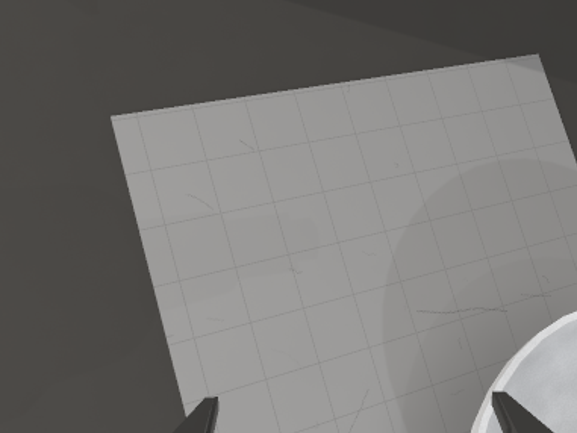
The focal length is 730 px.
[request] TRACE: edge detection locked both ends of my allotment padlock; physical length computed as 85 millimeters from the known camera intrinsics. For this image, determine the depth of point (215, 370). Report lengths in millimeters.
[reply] 293 millimeters
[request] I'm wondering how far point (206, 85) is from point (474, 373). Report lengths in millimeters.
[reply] 177 millimeters
